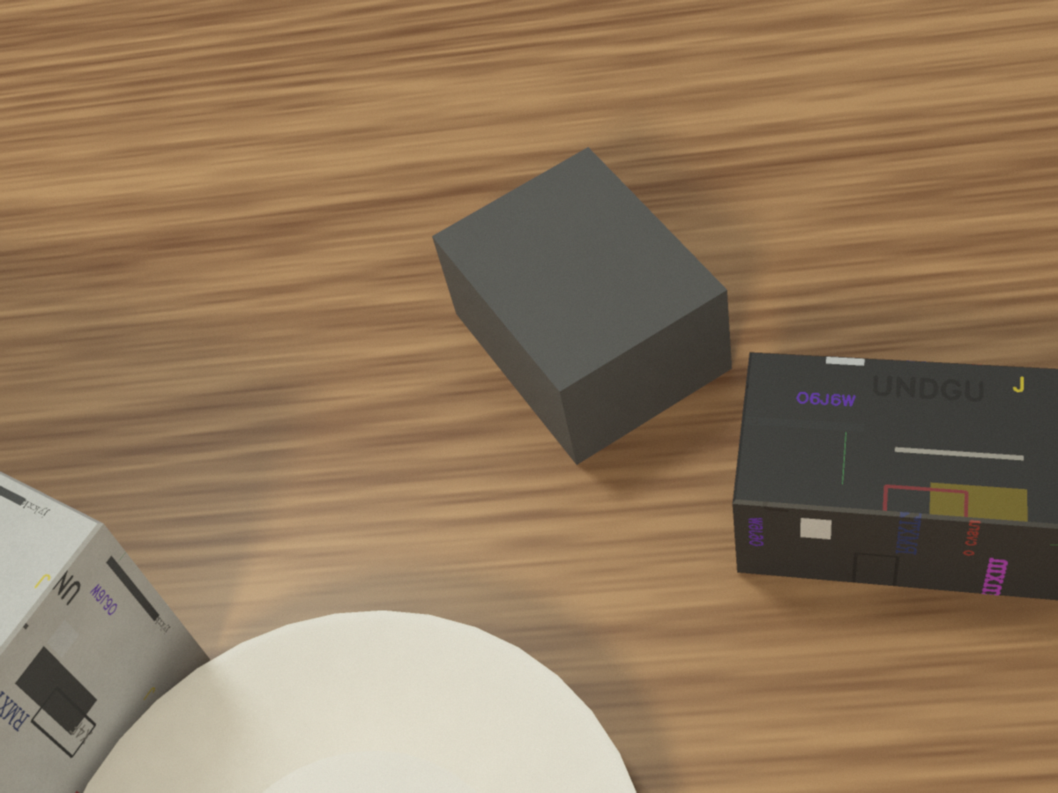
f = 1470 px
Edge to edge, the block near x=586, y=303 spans 6.4 cm.
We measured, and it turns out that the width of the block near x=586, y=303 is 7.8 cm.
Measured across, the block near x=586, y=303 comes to 7.8 cm.
